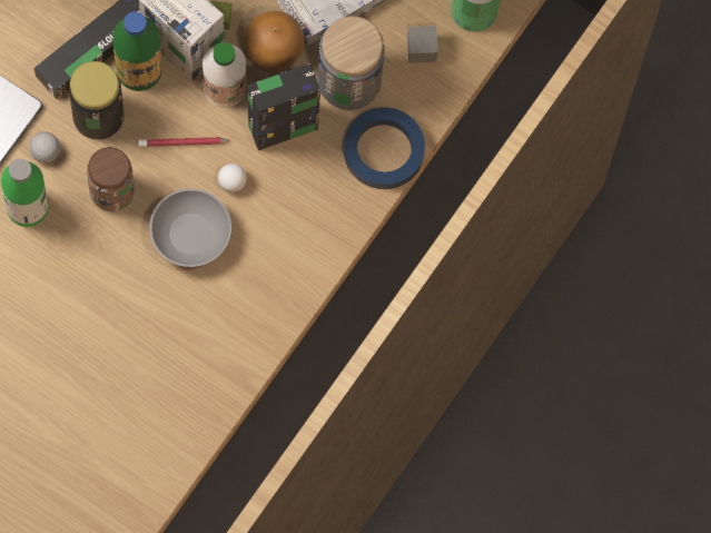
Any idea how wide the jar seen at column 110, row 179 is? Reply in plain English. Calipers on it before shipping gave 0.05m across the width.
The span of the jar seen at column 110, row 179 from edge to edge is 0.05m.
